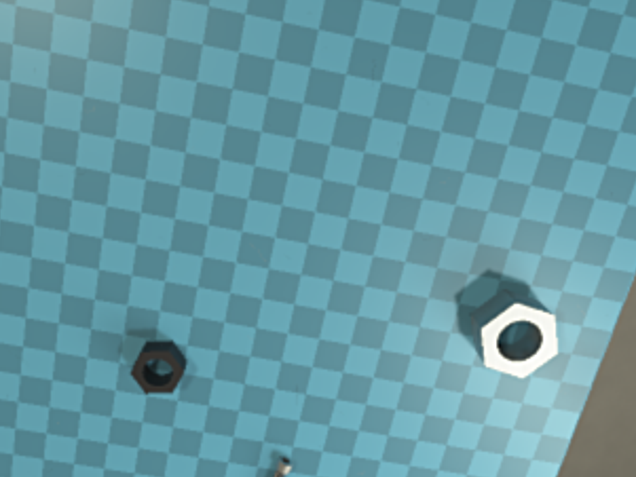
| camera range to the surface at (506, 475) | 40.8cm |
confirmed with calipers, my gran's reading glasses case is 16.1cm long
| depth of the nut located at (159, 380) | 36.4cm |
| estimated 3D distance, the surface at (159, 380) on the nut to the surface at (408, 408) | 14.4cm |
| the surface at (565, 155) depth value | 35cm |
